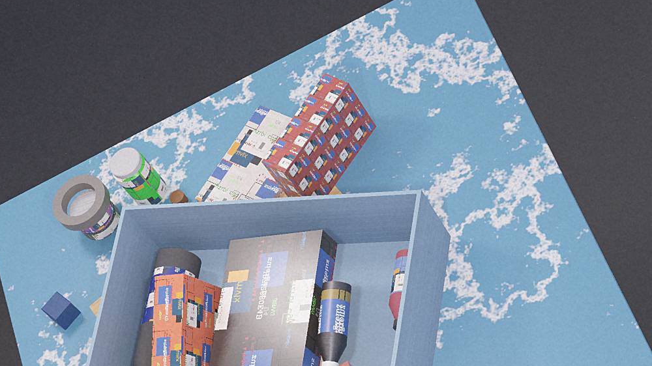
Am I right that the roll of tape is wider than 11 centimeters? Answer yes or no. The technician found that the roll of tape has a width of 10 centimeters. no
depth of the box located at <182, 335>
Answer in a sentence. It's 298 centimeters away.
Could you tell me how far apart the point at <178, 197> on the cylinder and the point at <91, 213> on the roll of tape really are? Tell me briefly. Straight line: 15 centimeters.
